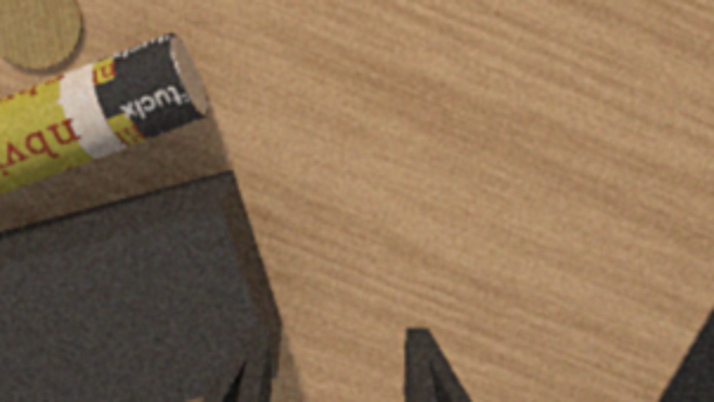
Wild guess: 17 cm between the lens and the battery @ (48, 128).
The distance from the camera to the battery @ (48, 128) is 20.3 cm.
